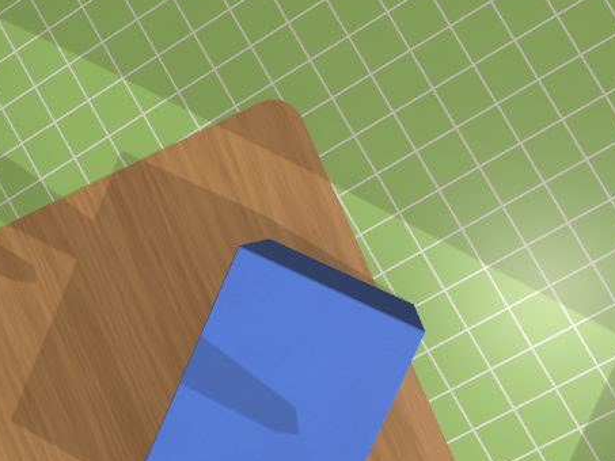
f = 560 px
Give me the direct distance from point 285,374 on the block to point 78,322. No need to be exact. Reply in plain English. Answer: Somewhere around 9 cm.
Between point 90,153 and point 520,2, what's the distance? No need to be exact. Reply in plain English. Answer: Roughly 16 cm in a straight line.
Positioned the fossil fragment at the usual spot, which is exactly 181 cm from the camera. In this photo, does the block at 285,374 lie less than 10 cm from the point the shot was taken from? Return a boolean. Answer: False
